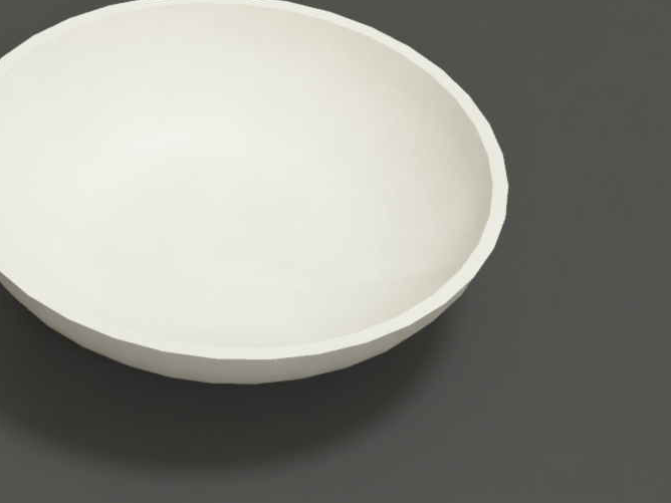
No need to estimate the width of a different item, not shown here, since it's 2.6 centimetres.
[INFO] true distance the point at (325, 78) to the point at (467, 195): 4.7 centimetres
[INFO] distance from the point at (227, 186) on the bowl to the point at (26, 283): 7.3 centimetres
